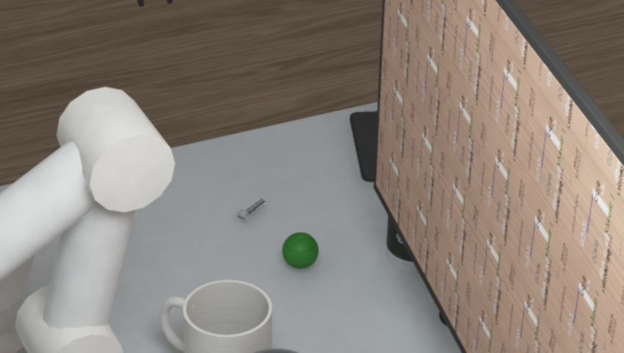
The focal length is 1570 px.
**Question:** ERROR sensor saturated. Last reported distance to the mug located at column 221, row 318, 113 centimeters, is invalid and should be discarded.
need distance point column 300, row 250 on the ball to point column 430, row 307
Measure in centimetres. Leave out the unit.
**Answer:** 15.1

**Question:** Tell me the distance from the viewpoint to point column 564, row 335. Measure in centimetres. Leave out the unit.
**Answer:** 117.9

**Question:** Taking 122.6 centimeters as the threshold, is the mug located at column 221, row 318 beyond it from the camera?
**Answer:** yes

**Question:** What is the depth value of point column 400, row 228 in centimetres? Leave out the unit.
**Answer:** 155.9

